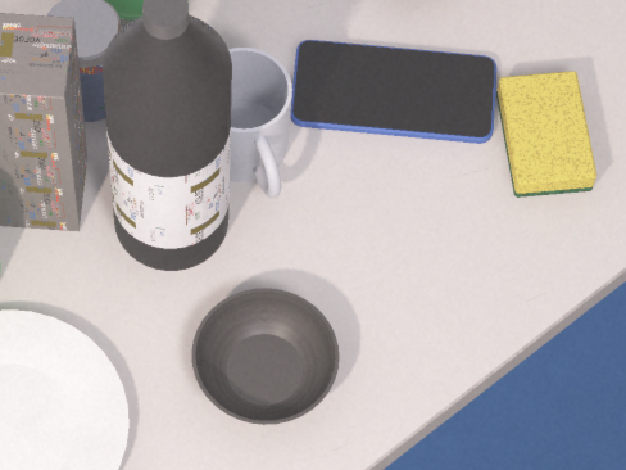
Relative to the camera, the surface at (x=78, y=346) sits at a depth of 1.71 metres.
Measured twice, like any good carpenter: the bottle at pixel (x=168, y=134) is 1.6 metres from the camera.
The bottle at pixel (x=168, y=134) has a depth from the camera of 1.6 metres.
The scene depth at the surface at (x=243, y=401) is 1.75 metres.
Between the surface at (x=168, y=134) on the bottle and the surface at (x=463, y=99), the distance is 0.35 metres.
